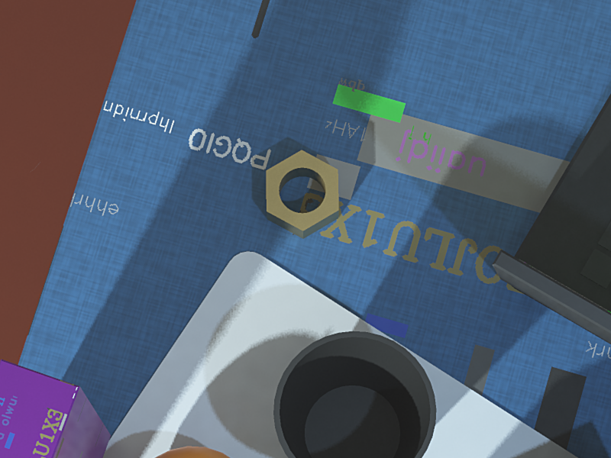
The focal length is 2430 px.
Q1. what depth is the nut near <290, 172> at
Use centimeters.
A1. 129.9 cm

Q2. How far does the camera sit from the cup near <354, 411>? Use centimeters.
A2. 128.4 cm

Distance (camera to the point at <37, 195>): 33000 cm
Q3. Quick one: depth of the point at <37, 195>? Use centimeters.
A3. I think there's been a mix-up: it looks like 211.9 cm, not 33000 cm.

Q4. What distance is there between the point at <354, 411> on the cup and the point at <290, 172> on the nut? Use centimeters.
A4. 13.3 cm

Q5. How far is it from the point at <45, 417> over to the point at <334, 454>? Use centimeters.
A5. 21.8 cm

